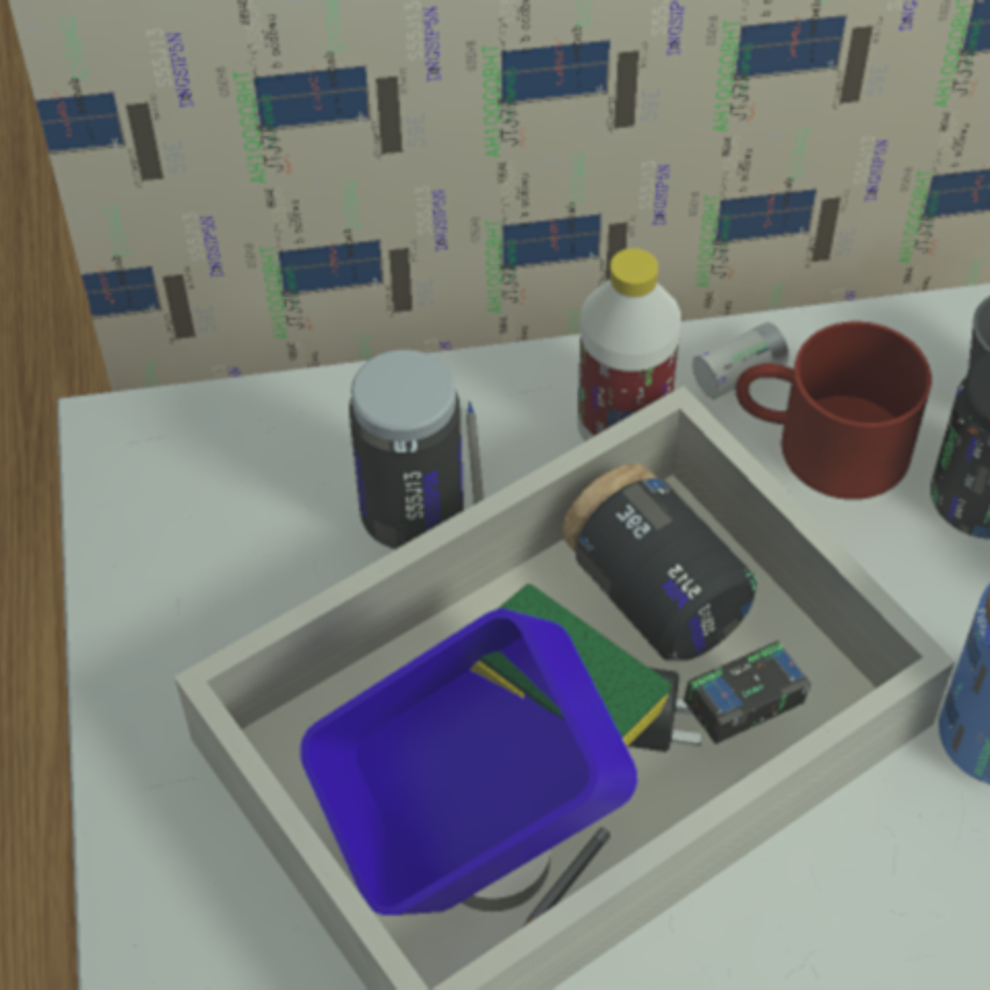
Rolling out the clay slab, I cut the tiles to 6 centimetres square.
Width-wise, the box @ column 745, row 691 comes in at 4 centimetres.
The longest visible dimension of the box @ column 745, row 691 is 7 centimetres.
